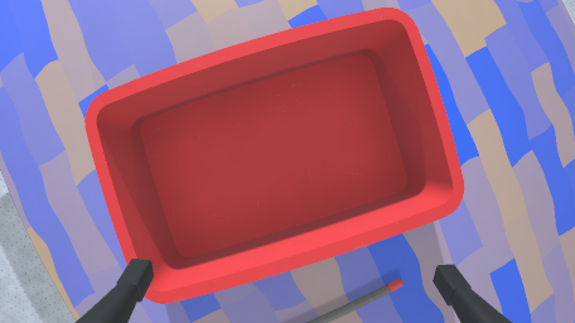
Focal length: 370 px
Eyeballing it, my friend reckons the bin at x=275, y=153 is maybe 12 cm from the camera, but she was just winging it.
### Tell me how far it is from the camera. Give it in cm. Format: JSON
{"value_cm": 27.7}

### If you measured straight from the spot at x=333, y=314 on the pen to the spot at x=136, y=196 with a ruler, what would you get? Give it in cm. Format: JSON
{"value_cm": 17.7}

